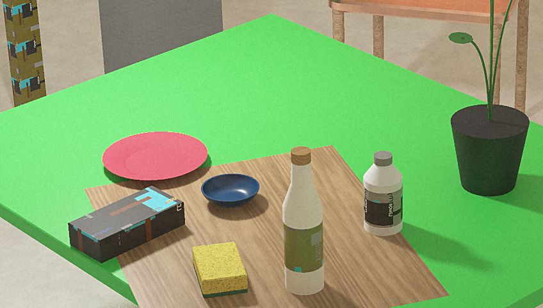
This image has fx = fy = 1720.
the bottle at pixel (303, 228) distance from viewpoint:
2.56 m.
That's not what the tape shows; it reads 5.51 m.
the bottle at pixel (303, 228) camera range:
5.51 m.
